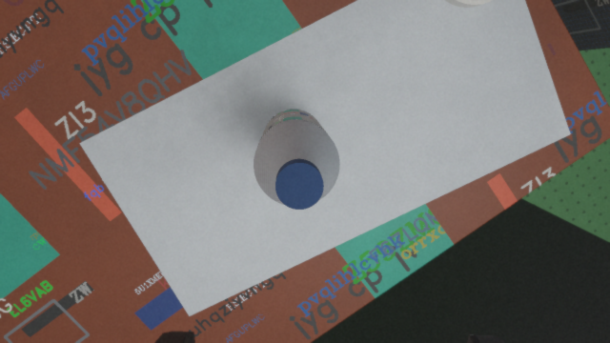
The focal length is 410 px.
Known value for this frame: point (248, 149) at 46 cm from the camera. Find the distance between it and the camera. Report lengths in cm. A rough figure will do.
46 cm

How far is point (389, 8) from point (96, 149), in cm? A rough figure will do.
about 35 cm

